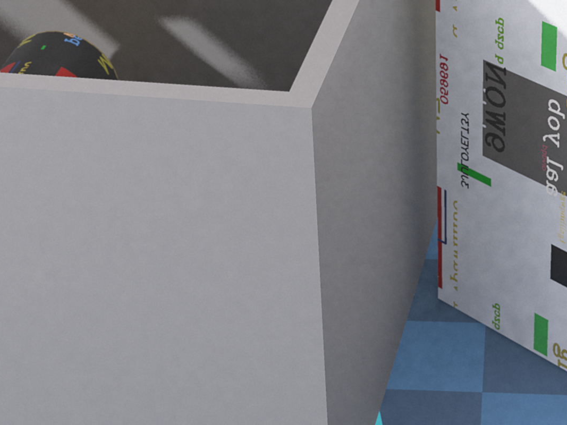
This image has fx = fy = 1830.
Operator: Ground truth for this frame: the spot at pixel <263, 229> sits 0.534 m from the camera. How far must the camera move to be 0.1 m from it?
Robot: That comes to 0.434 m.
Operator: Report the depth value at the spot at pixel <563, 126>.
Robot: The depth is 0.627 m.
